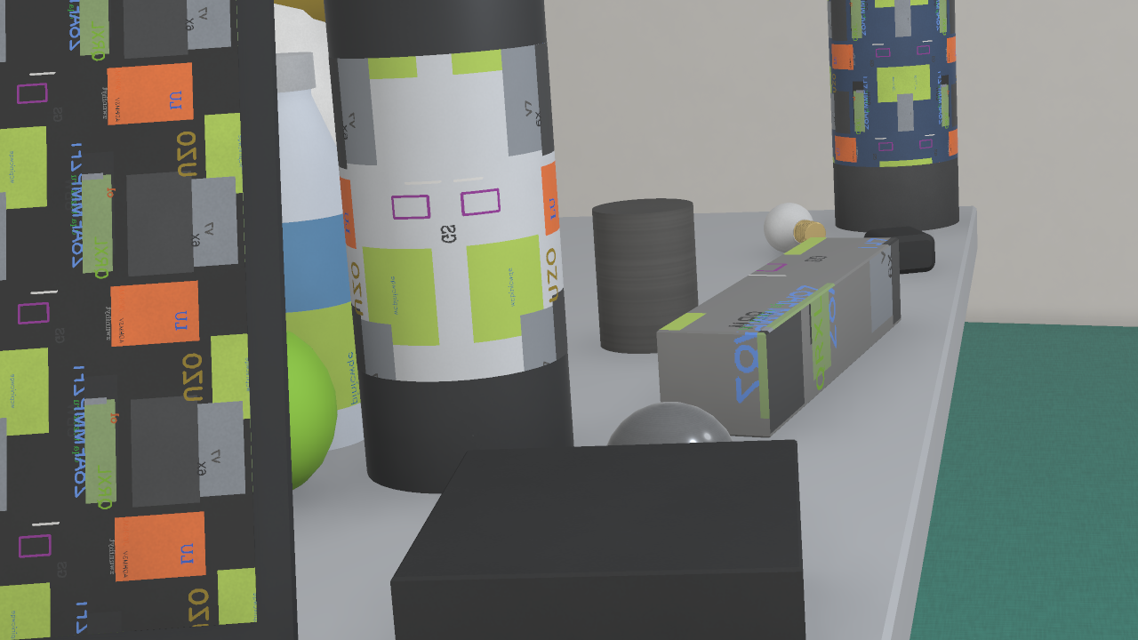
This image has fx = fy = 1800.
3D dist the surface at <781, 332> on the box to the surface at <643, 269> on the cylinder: 14.2 cm.
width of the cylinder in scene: 4.5 cm.
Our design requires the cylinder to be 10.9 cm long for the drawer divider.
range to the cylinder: 80.2 cm.
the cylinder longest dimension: 7.1 cm.
